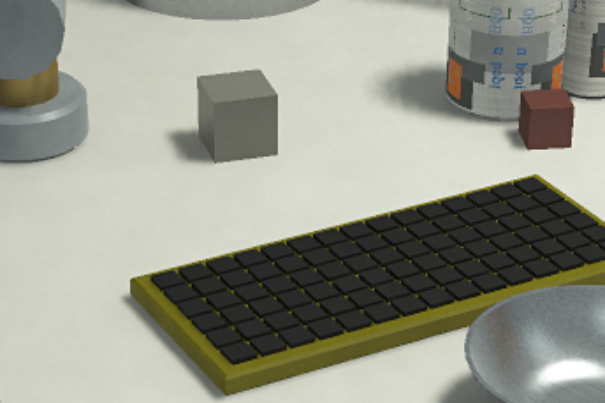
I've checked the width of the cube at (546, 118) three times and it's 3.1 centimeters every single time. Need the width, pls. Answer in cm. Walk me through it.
True size ≈ 3.1 cm (from the question)
So the width is 3.1 cm.
